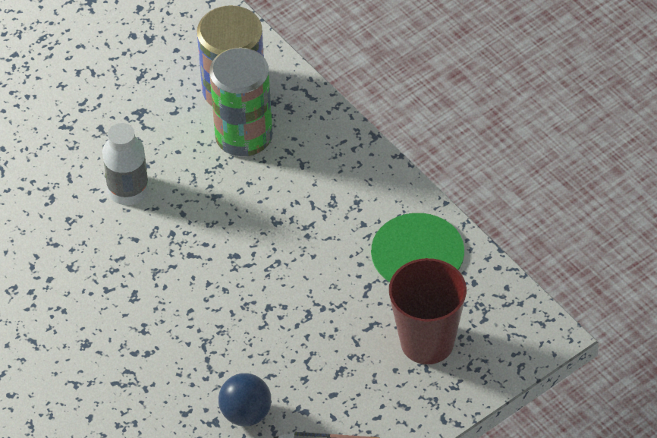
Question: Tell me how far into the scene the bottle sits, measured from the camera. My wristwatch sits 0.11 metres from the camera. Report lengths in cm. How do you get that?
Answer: True size: about 4.6 cm
Endpoints: (104, 166), (145, 161)
Apparent size = sqrt((145 - 104)^2 + (166 - 161)^2) = 41 px
Focal length: about 3040 px
Distance = focal length * true size / apparent size = 3040 * 4.6 / 41 = 341.1 cm
